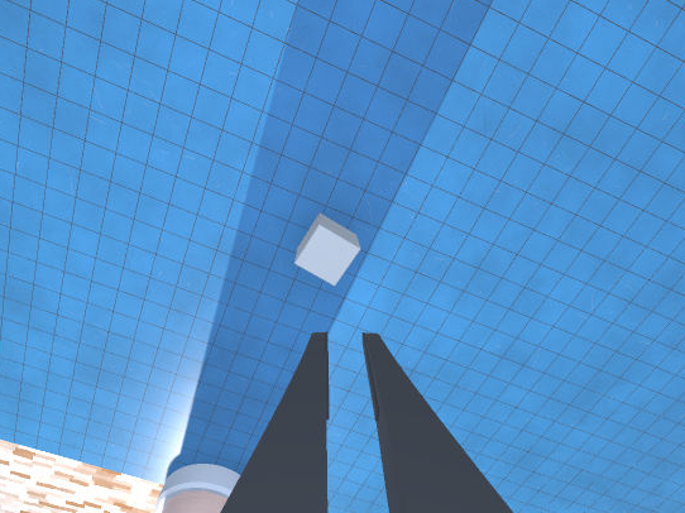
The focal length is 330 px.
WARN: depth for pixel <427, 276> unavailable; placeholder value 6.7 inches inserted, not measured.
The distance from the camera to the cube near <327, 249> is 8 inches.
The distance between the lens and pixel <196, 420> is 11.3 inches.
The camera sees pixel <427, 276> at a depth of 9.8 inches.
